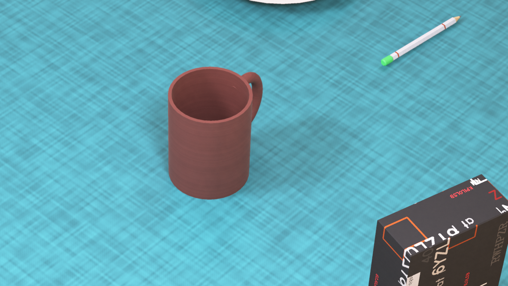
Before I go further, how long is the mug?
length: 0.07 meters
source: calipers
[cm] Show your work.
Actual size = 7.0 cm (given)
There's nothing to calculate: the length is 7.0 cm.
